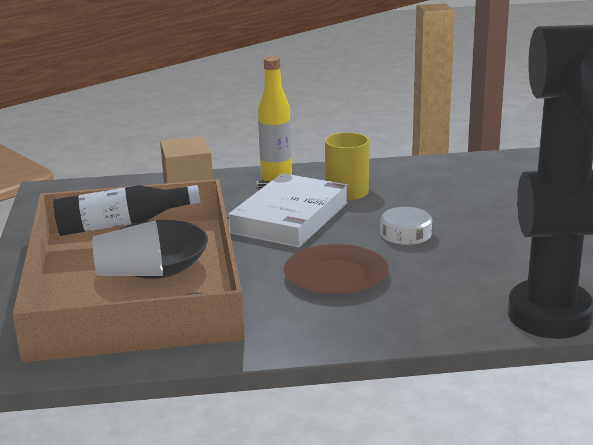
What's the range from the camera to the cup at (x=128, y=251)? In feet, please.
About 4.5 ft from the camera.

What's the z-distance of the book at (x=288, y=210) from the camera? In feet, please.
I'd estimate 5.3 ft.

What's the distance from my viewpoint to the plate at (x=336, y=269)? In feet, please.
Estimated at 4.9 ft.

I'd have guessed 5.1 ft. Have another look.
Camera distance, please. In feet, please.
4.9 ft from the camera.

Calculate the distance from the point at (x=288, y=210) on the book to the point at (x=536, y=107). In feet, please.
9.6 ft

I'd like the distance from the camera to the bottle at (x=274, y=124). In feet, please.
Depth: 5.8 ft.

